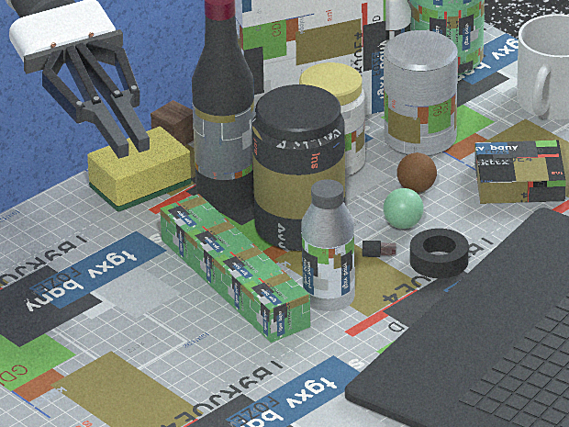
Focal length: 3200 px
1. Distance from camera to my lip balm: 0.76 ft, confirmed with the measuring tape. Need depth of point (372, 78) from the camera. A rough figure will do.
11 ft
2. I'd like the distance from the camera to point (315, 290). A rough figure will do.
10 ft
